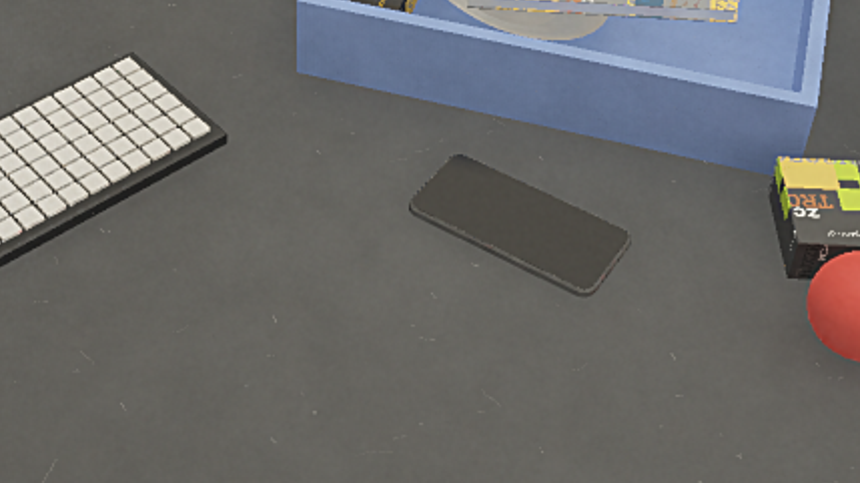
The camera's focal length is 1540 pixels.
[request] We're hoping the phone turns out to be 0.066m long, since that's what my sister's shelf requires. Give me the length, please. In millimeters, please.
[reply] About 151 mm
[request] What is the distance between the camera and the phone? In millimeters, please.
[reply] About 1127 mm
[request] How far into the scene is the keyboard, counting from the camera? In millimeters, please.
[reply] About 1150 mm
